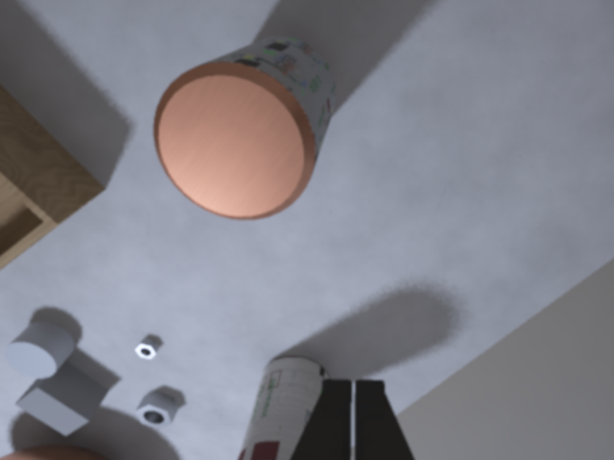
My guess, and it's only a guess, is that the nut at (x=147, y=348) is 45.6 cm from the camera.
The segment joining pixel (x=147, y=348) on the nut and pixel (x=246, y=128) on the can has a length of 31.4 cm.
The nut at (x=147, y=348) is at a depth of 41.1 cm.
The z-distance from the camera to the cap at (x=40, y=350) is 38.9 cm.
